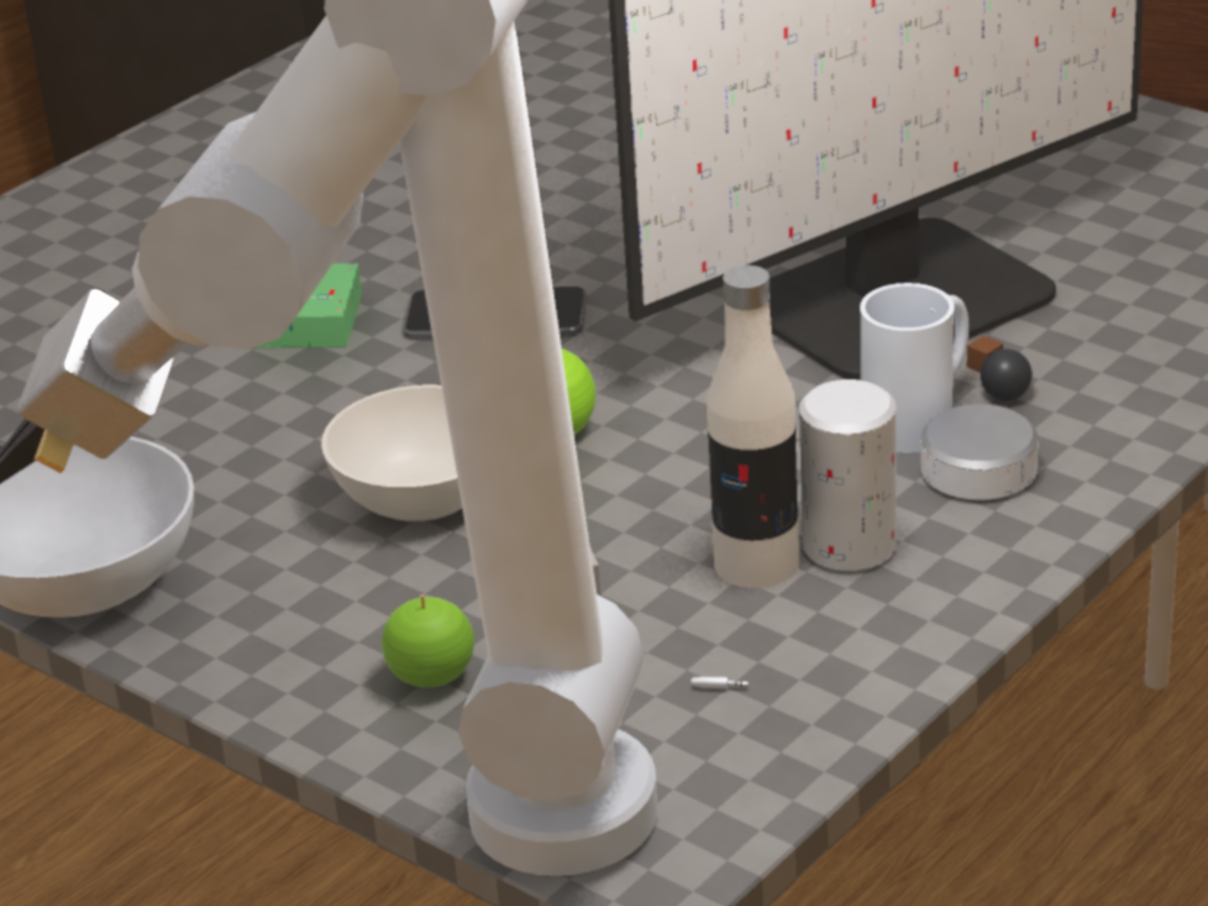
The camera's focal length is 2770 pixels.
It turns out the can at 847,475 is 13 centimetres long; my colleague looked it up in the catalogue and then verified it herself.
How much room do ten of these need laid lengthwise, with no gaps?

130 centimetres

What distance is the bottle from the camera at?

182 centimetres

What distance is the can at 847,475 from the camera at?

185 centimetres

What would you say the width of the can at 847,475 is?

6 centimetres

